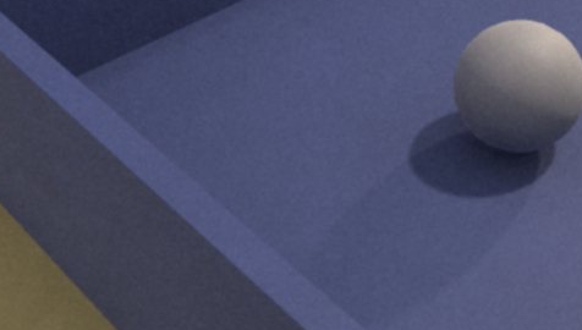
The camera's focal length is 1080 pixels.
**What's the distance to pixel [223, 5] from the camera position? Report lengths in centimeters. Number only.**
39.6

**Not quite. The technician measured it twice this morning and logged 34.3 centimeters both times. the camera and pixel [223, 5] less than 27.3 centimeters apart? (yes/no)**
No.

